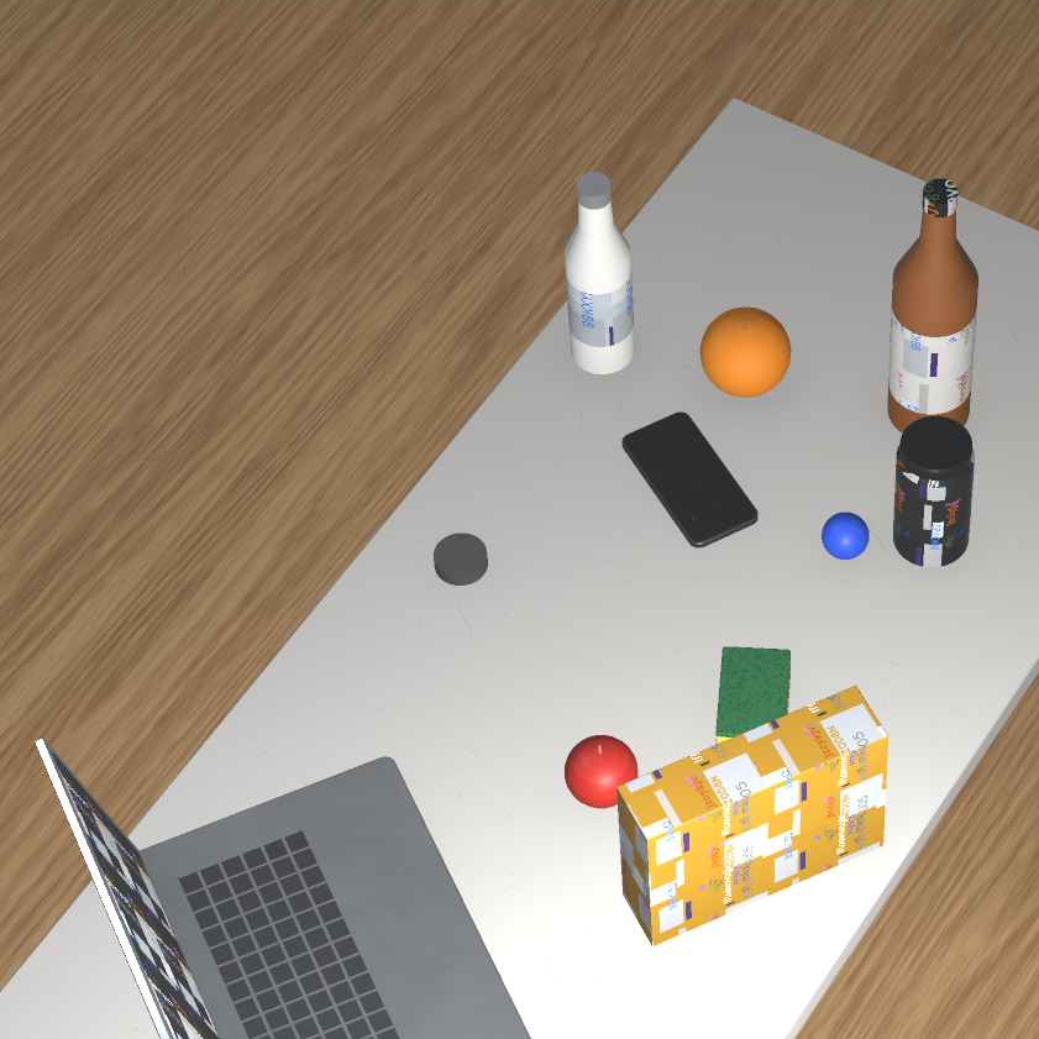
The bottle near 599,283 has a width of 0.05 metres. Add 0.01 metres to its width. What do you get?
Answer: 0.06 metres
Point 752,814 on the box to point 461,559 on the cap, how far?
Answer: 0.39 metres
